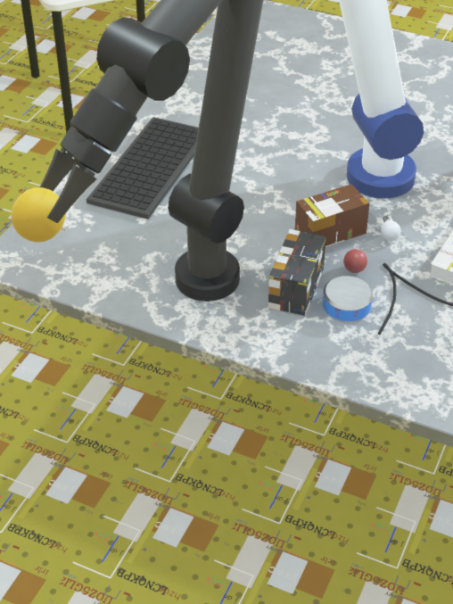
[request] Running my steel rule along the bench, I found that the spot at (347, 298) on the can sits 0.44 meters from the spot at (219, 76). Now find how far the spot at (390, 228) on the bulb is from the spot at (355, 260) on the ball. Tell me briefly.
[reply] 0.12 meters
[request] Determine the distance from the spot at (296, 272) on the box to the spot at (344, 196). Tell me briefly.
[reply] I get 0.23 meters.
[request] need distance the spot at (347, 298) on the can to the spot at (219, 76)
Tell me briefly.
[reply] It's 0.44 meters, as stated.
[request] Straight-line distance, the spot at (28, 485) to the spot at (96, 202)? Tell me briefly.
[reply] I get 0.68 meters.
